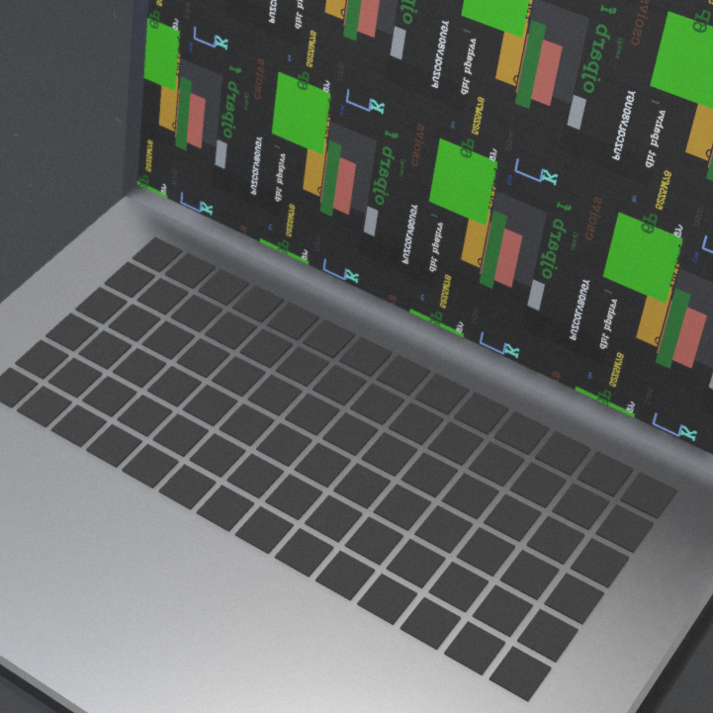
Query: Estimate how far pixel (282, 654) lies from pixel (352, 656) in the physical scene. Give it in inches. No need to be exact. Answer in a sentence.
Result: It comes to 1 inch.
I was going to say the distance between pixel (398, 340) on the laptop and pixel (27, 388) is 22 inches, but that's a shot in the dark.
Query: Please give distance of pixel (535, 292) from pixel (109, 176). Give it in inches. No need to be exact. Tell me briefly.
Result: Around 10 inches, point to point.
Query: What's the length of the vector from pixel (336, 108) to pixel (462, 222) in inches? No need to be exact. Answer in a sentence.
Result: The distance is about 3 inches.
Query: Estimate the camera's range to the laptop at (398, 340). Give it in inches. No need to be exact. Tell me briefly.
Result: Close to 27 inches.
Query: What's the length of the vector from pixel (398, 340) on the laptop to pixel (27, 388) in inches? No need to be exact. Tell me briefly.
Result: Close to 6 inches.
